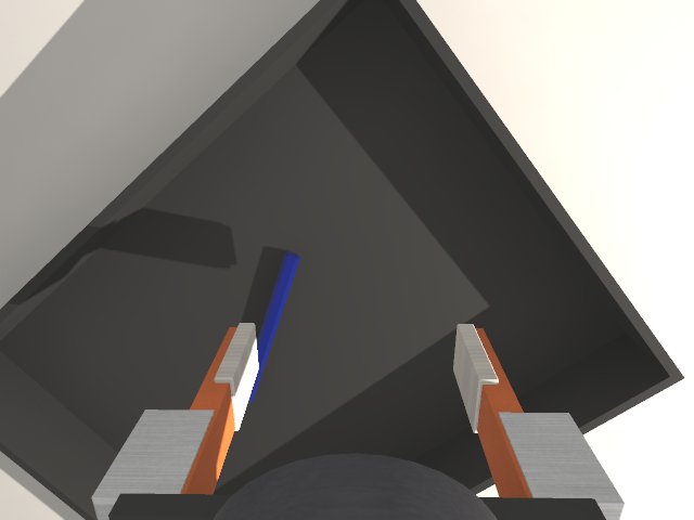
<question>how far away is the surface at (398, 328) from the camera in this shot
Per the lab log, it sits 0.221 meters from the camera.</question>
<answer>0.221 meters</answer>
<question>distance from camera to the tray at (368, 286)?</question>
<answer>approximately 0.215 meters</answer>
